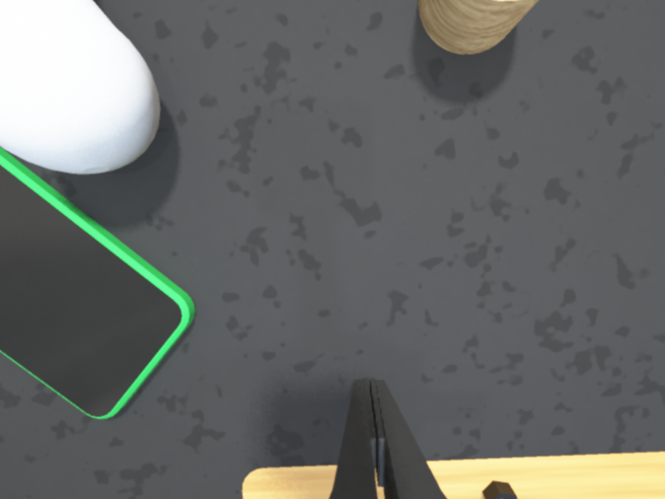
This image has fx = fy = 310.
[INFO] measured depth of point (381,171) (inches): 4.9
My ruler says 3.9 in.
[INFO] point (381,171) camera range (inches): 3.9
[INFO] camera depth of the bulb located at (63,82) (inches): 2.6
